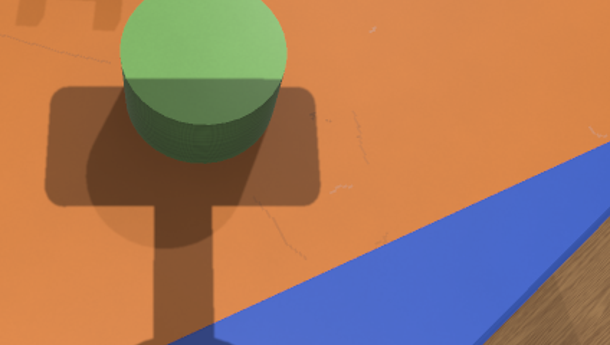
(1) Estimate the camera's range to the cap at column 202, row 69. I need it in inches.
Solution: 7.2
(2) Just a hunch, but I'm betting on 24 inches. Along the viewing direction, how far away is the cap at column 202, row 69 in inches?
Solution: 7.2
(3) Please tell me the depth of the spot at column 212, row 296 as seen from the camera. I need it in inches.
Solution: 7.4
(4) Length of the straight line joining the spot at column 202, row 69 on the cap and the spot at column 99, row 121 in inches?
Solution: 1.4
